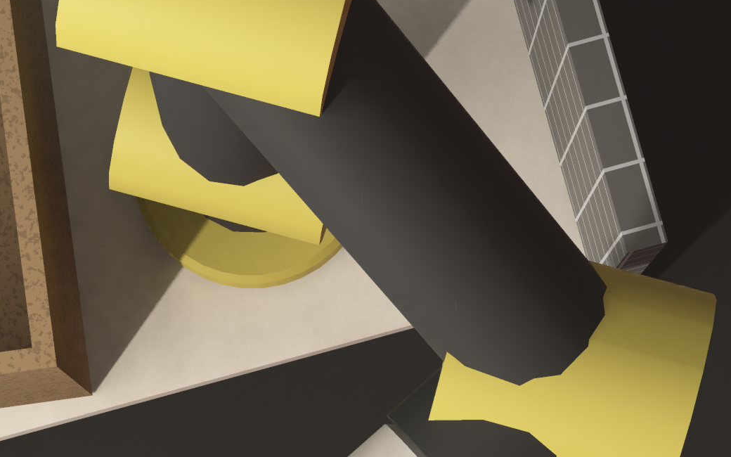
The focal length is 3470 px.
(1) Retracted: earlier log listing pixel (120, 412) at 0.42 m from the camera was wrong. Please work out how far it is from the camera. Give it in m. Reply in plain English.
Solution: Around 2.67 m.
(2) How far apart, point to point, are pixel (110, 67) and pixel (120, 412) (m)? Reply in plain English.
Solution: Just about 0.85 m.
